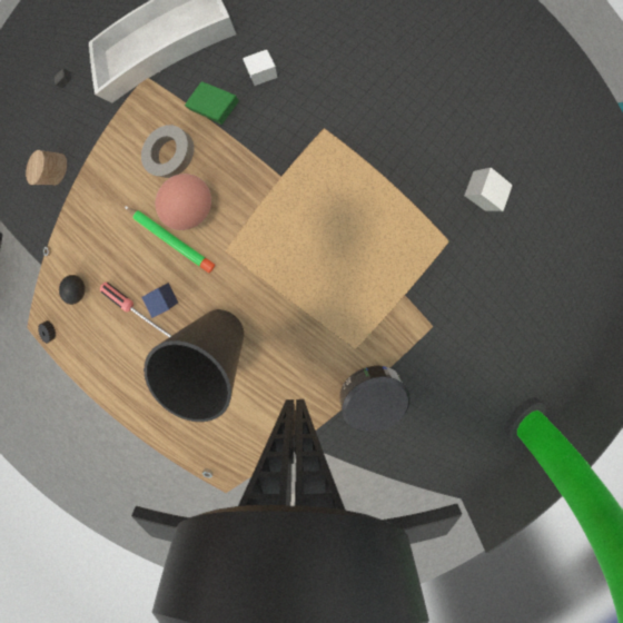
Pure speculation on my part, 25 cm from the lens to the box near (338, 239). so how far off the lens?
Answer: 24.4 cm
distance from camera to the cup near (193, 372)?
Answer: 26.5 cm
